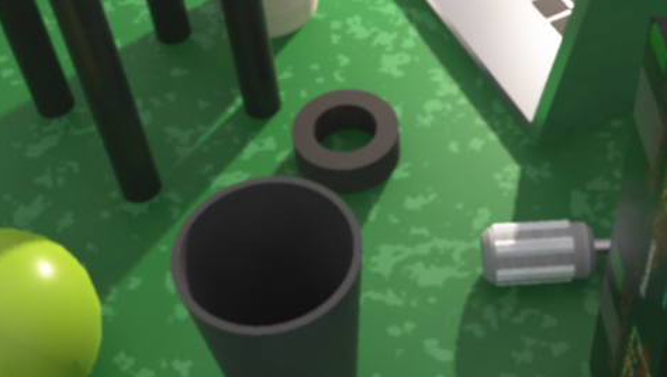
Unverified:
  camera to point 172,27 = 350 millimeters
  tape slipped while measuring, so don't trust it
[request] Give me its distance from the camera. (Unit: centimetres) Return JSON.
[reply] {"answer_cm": 60.3}
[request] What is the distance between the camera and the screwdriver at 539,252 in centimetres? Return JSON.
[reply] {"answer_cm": 47.4}
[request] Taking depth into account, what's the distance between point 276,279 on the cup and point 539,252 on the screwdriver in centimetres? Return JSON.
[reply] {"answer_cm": 11.8}
